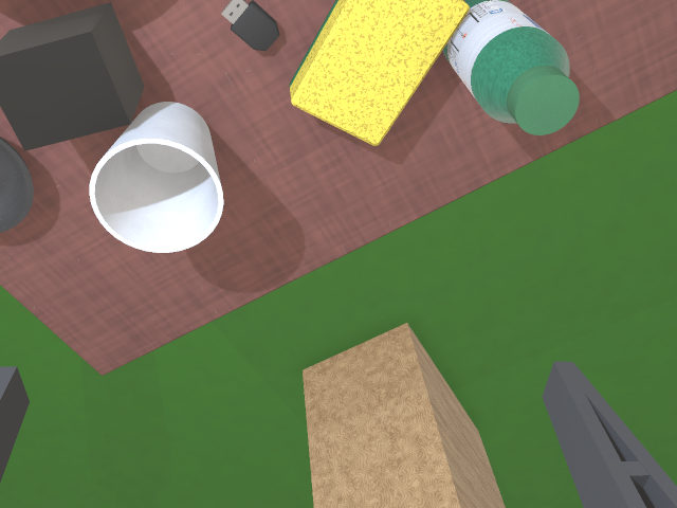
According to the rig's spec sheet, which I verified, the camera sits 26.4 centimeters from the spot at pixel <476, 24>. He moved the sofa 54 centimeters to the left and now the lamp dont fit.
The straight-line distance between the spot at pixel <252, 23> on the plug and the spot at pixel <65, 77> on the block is 8.1 centimeters.
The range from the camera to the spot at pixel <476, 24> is 26.4 centimeters.
